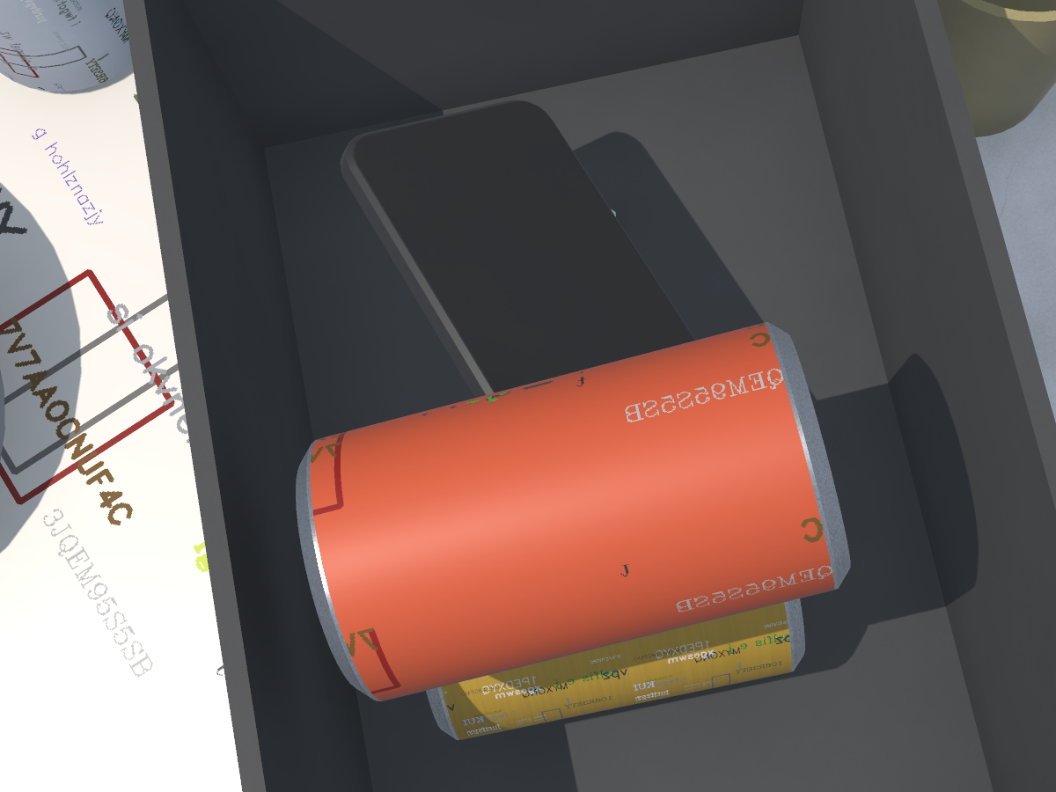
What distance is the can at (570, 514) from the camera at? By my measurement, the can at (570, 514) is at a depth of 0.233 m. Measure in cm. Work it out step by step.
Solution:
Depth ≈ 23.3 cm (as stated)
No estimate is needed, so the answer is 23.3 cm.
